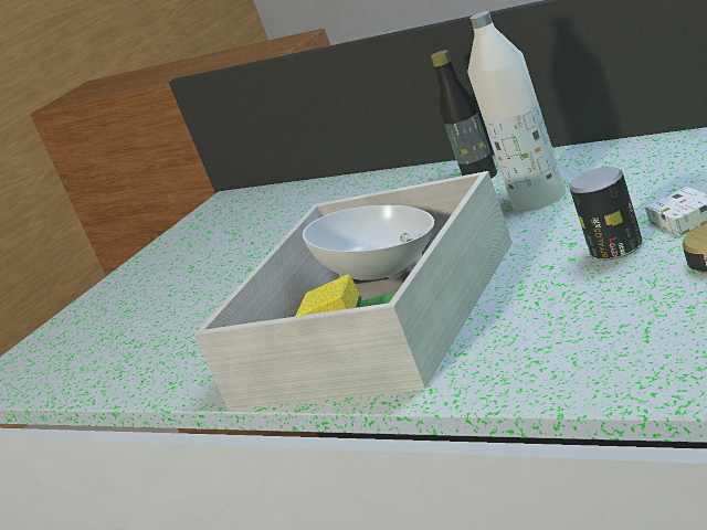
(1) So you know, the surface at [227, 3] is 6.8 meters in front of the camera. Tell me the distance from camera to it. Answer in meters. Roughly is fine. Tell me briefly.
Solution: 6.8 meters, as you mentioned.
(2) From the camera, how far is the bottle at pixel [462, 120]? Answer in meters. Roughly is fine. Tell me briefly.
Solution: That's 2.9 meters.
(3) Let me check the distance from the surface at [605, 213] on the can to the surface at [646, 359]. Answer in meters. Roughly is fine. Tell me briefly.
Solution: It comes to 0.4 meters.
